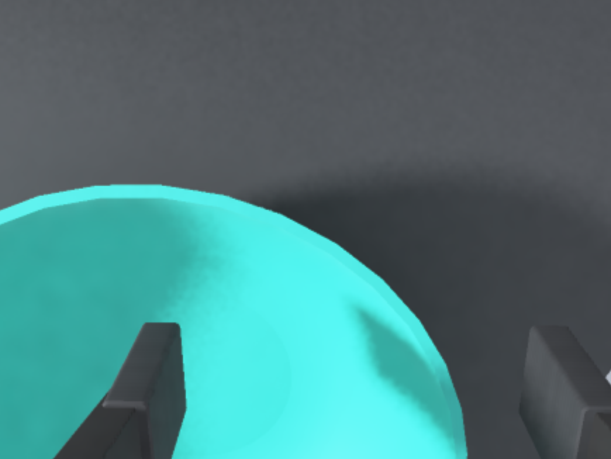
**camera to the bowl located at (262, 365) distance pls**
around 21 cm

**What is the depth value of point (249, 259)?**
around 19 cm

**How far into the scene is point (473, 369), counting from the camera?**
around 21 cm

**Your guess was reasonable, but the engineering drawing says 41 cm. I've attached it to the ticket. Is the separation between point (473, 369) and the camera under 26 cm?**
no

